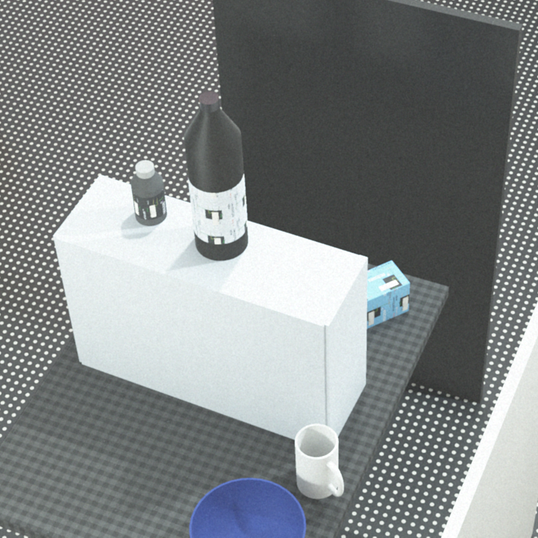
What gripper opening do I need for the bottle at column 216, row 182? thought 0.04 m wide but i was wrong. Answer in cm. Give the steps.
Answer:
Distance from the camera ≈ 230.6 cm
Edge pixels: (188, 179), (243, 173)
Apparent size = √((243 − 188)² + (179 − 173)²) = 55 px
Focal length ≈ 1490 px
Real size = distance from the camera × apparent size ÷ focal length = 230.6 × 55 ÷ 1490 = 8.5 cm
